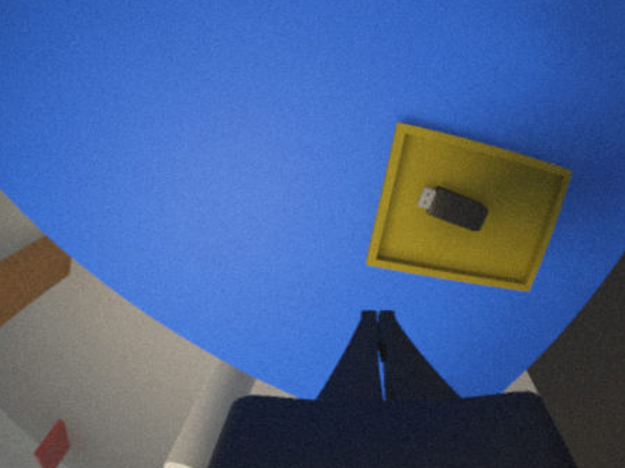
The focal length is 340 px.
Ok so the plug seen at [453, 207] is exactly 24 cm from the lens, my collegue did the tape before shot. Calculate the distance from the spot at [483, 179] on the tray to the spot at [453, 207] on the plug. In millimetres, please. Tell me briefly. Straight line: 34 mm.
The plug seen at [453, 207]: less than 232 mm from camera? No
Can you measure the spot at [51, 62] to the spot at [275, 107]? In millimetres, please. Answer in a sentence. I get 272 mm.
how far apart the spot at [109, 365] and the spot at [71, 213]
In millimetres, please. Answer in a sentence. It comes to 1782 mm.
